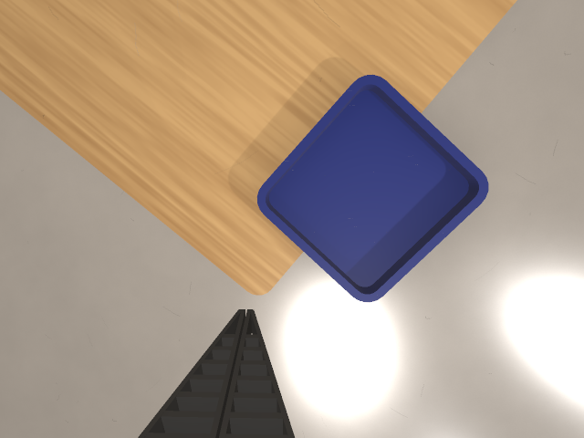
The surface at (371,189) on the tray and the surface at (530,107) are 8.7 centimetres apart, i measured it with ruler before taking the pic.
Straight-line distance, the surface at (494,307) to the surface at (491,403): 5.8 centimetres.
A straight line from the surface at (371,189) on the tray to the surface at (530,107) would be 8.7 centimetres long.
